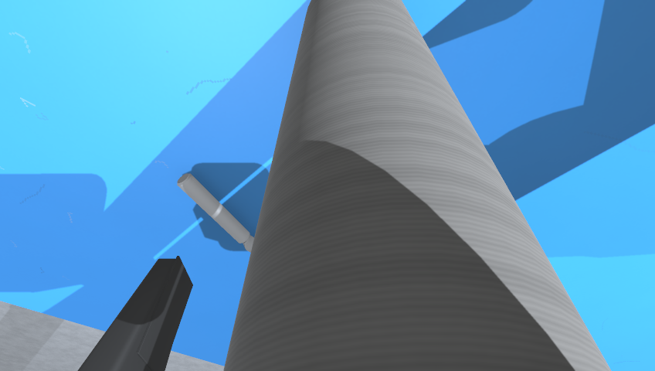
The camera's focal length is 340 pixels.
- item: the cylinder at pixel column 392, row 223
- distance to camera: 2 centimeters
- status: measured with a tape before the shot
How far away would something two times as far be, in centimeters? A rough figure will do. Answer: 4 centimeters.
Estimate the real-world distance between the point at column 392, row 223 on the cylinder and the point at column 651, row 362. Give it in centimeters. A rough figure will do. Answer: 32 centimeters.
